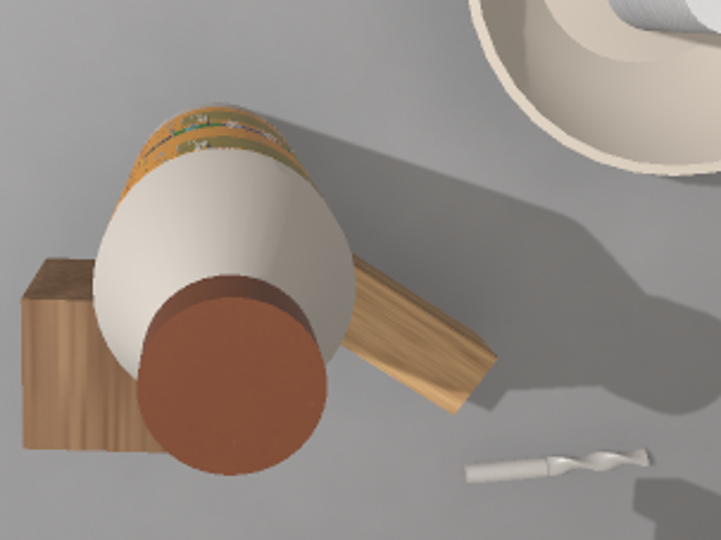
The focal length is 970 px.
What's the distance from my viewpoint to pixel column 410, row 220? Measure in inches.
13.2

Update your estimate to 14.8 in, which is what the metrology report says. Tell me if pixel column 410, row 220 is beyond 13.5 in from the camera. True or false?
True.

